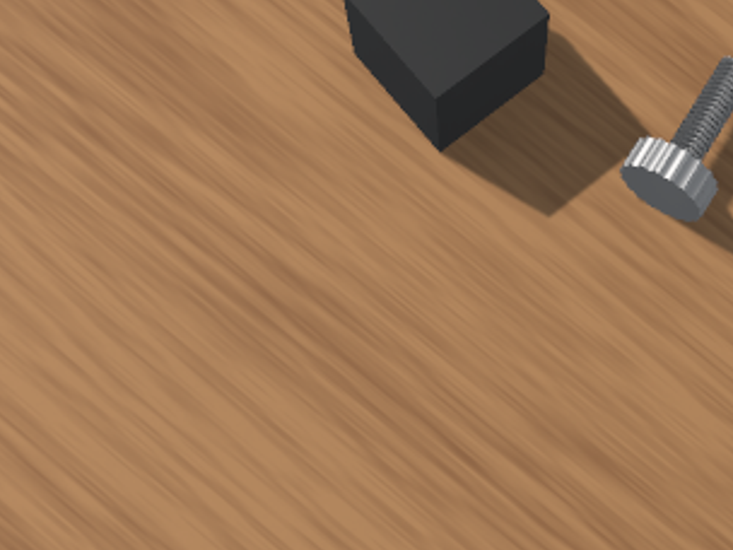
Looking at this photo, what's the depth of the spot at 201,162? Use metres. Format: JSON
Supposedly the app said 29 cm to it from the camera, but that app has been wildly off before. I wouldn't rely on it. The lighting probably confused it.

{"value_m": 0.24}

